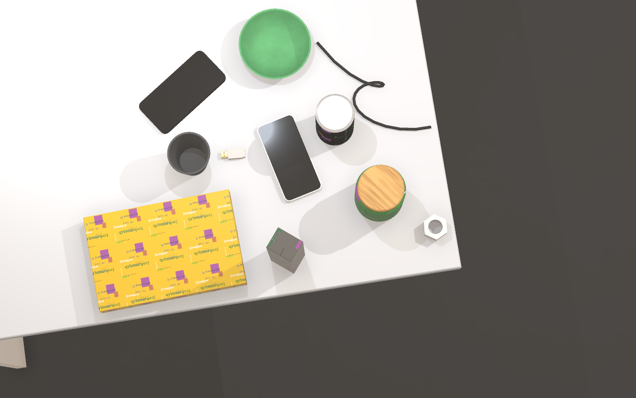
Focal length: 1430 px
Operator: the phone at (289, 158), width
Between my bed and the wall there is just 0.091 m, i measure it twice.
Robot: Roughly 0.07 m
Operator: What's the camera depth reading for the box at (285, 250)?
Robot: Roughly 2.28 m
